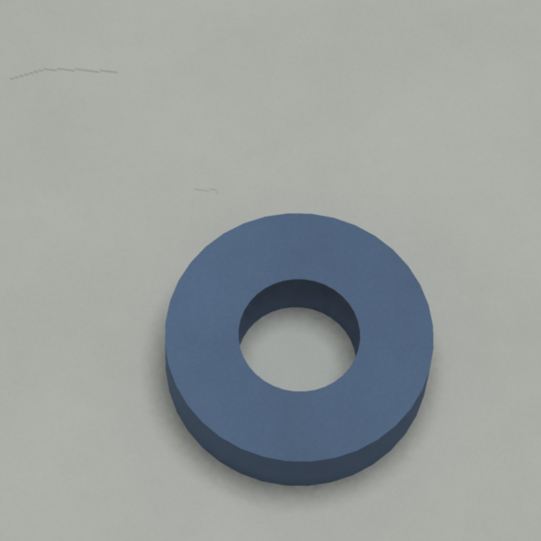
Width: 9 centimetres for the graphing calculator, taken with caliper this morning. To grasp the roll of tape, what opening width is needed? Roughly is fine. 7 centimetres
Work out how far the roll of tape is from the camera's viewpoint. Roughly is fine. 68 centimetres
